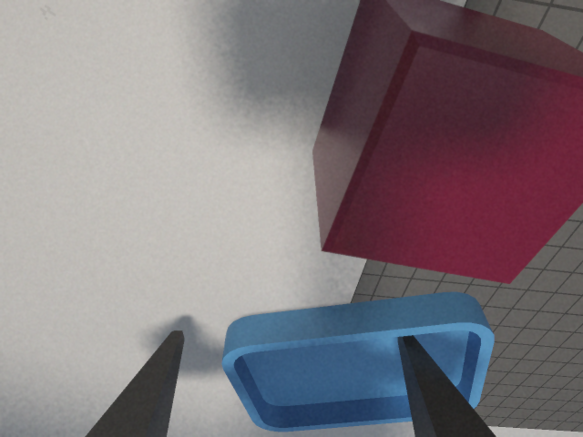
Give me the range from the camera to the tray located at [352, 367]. About 162 millimetres from the camera.
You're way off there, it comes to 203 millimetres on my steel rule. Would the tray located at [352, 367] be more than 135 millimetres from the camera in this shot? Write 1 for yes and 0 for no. 1
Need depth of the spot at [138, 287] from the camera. That's 170 millimetres.
